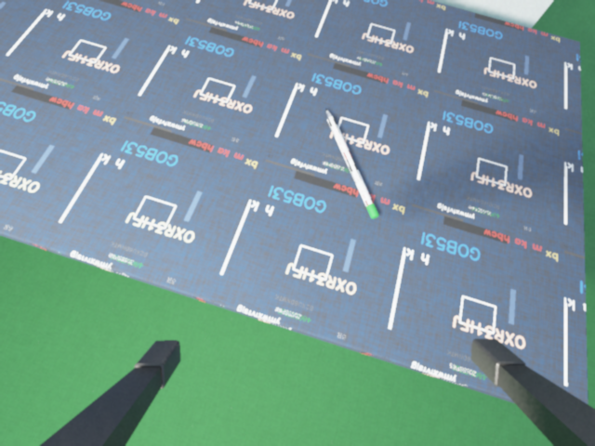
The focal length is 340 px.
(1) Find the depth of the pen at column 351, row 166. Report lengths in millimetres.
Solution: About 373 millimeters
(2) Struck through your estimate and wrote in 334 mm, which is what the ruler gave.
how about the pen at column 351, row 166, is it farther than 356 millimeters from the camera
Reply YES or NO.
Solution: NO
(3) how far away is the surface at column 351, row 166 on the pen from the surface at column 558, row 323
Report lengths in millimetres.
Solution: About 233 millimeters
